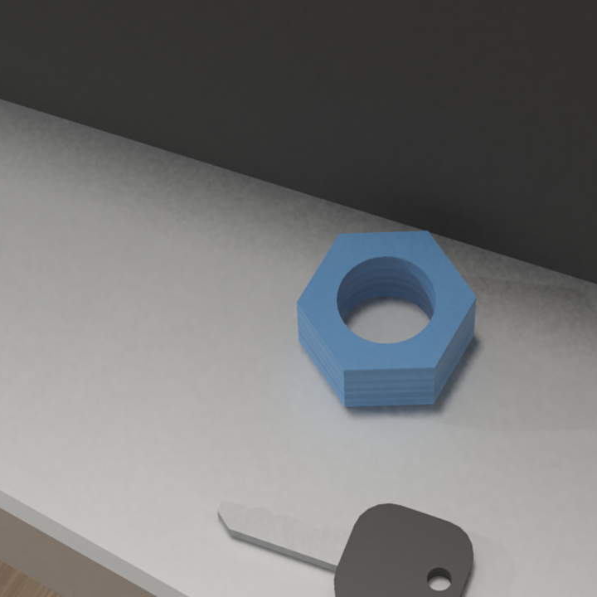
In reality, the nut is 2.9 cm wide.
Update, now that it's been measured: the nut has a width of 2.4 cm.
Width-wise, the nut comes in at 2.4 cm.
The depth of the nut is 38.7 cm.
